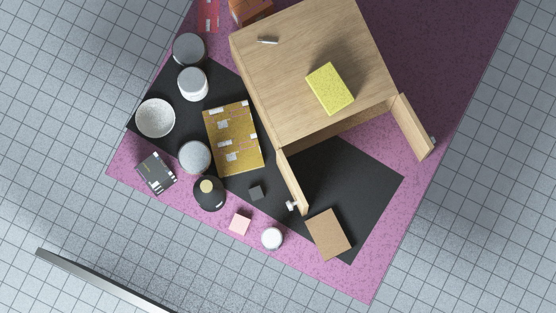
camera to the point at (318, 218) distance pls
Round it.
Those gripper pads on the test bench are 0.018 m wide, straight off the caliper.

About 4.2 m.

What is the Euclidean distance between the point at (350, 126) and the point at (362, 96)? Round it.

About 0.3 m.

